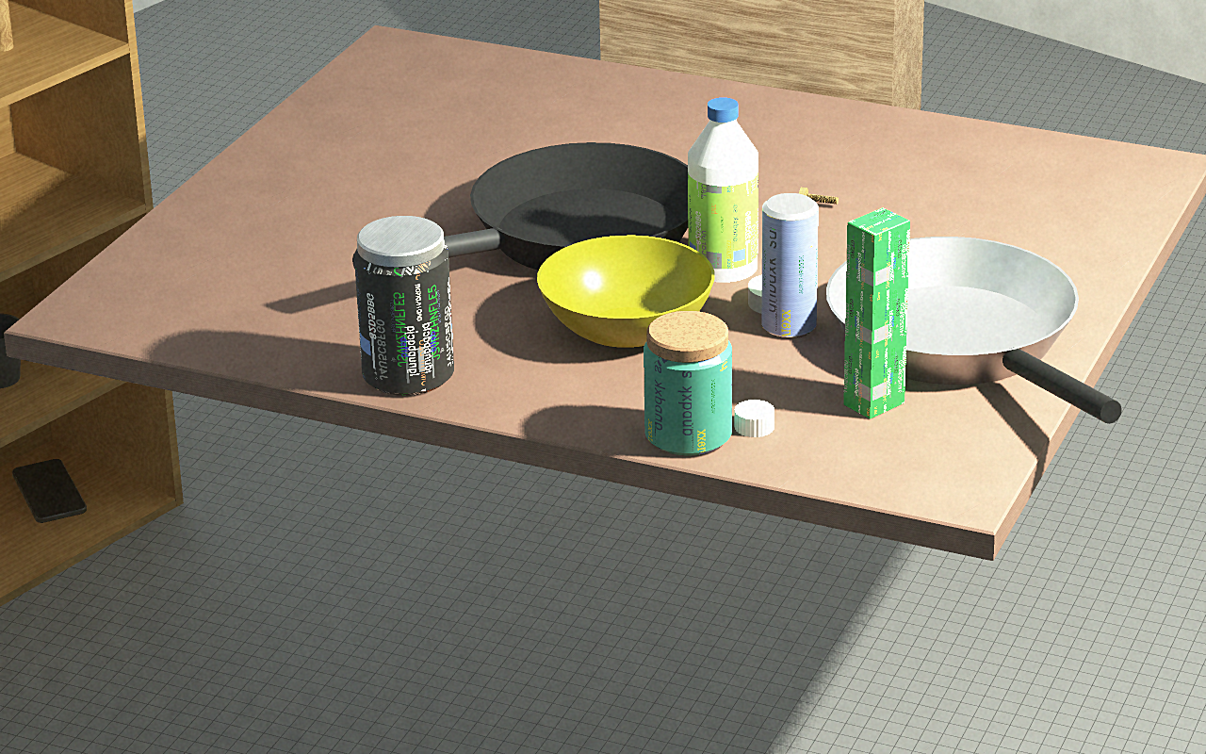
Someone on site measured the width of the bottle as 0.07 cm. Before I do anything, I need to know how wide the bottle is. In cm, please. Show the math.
0.07 cm can't be right, so I'll go by the picture.
Depth ≈ 308.7 cm
Edges: (688, 189), (757, 189)
Apparent span = 757 - 688 = 69 px
Focal length ≈ 3140 px
Real span = depth * apparent span / focal length = 308.7 * 69 / 3140 = 6.8 cm
